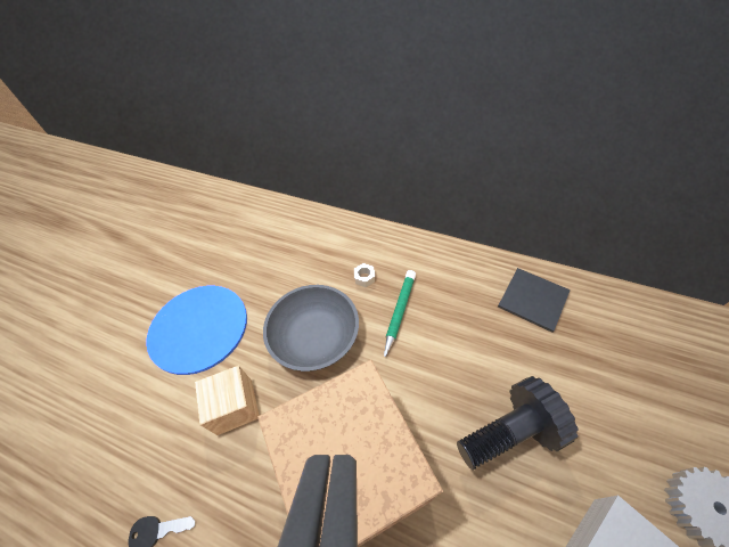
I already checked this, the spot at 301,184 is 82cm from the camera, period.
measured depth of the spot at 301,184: 82cm
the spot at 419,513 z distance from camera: 24.1cm
